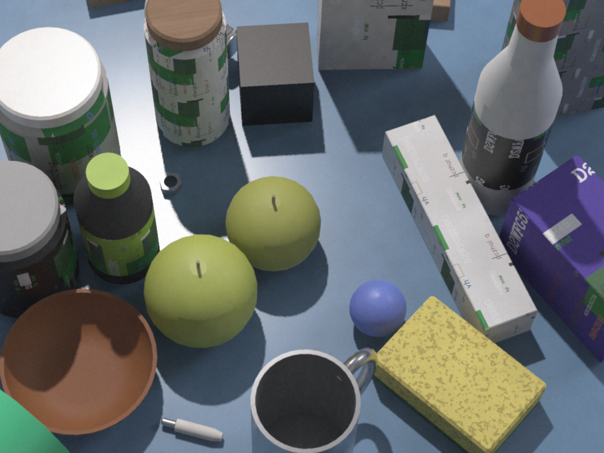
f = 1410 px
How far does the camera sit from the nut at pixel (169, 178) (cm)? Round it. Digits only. 112
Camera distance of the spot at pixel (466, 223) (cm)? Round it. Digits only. 107
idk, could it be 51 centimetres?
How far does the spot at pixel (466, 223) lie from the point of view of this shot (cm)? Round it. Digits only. 107
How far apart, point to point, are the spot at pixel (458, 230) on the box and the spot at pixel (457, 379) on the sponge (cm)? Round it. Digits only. 12
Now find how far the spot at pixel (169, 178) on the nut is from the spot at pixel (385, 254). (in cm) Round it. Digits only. 18
